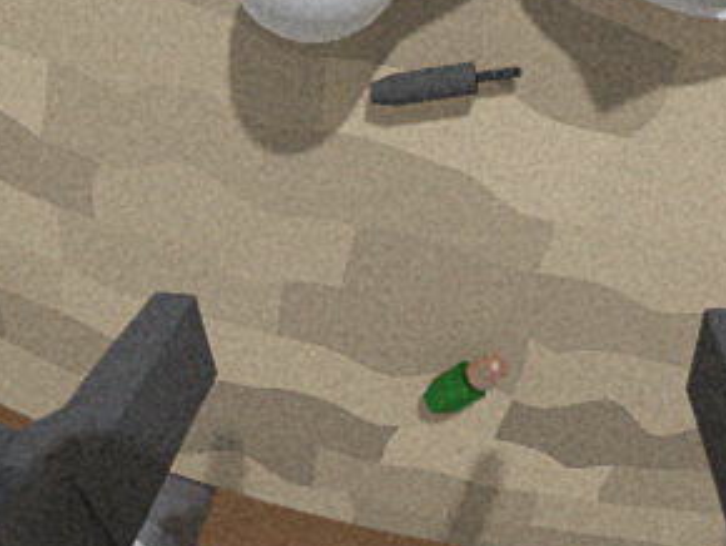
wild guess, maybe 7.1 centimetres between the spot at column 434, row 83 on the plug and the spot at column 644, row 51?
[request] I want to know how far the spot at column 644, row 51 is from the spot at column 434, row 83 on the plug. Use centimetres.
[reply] 6.6 cm
